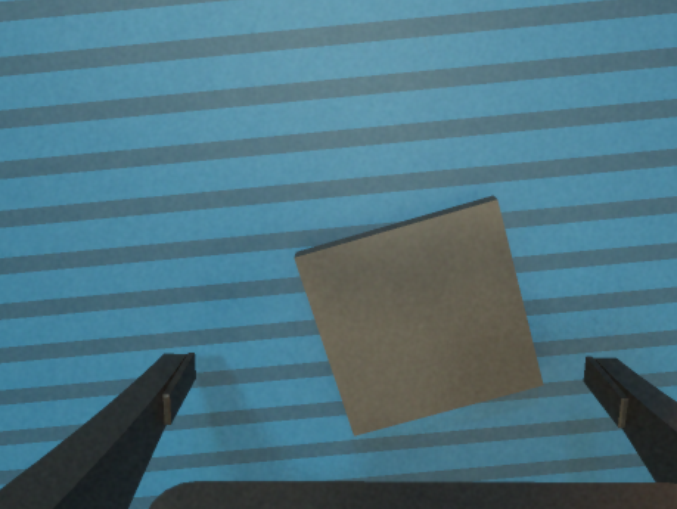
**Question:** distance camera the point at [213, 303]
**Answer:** 17.1 cm

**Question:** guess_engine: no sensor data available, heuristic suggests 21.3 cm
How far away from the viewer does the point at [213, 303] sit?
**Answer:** 17.1 cm

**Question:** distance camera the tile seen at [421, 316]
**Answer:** 16.5 cm

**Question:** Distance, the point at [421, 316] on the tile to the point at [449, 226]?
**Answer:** 2.5 cm

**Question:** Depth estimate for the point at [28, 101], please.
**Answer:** 15.7 cm

